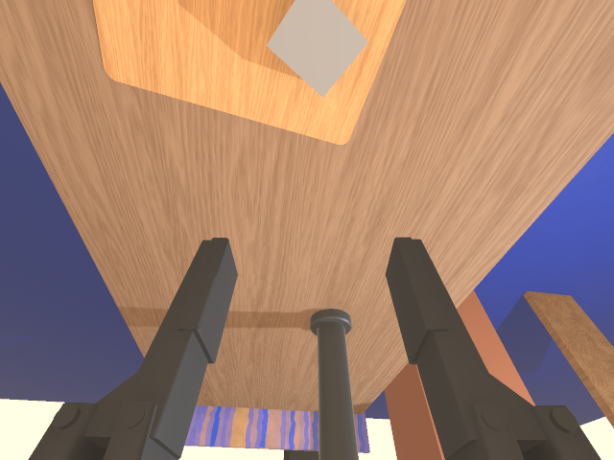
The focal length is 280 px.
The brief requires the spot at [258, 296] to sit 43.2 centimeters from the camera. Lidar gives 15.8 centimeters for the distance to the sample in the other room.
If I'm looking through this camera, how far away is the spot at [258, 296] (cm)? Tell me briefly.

Maybe 56.4 centimeters.

